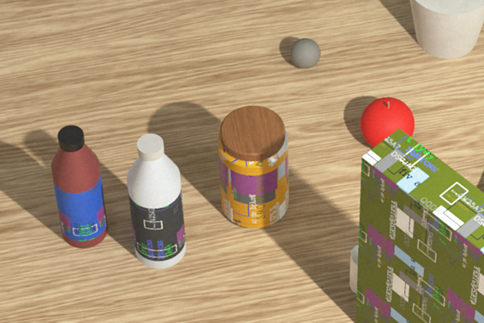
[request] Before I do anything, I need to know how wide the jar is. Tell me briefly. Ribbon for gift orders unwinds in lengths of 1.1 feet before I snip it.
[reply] Around 0.3 feet, I'd say.
